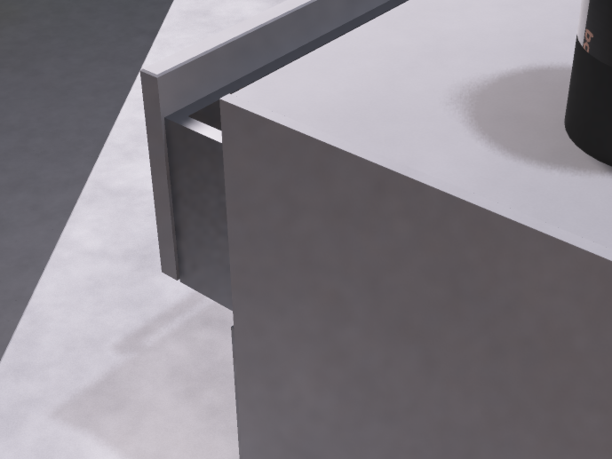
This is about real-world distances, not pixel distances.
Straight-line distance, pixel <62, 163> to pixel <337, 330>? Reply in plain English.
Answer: Somewhere around 217.4cm.
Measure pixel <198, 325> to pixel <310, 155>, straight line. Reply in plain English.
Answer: The distance is about 34cm.
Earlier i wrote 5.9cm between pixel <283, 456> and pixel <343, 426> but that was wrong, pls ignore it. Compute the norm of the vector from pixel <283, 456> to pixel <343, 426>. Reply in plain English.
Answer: Approximately 6.2cm.
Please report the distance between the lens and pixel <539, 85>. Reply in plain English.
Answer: Maybe 47.6cm.
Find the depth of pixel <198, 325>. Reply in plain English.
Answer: About 76.2cm from the camera.
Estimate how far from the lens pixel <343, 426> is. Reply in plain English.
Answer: Depth: 51.8cm.
